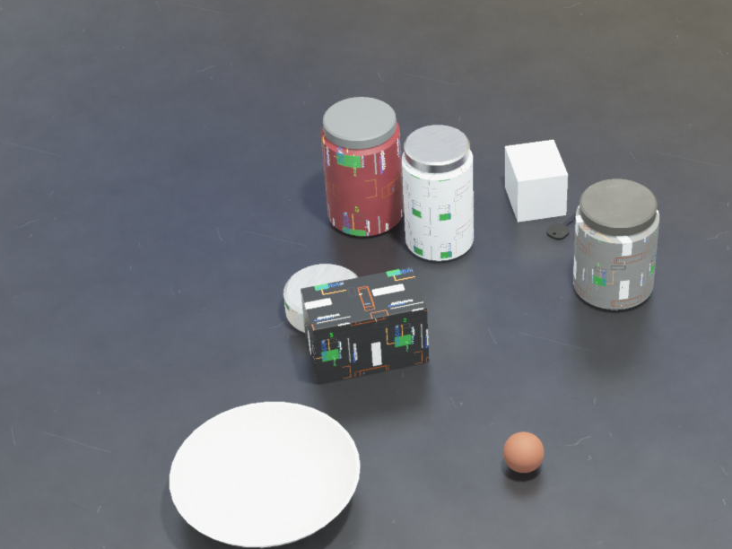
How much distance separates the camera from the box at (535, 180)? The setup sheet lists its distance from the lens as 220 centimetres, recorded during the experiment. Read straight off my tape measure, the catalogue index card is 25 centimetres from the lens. 220 centimetres
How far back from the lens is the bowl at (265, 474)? approx. 192 centimetres
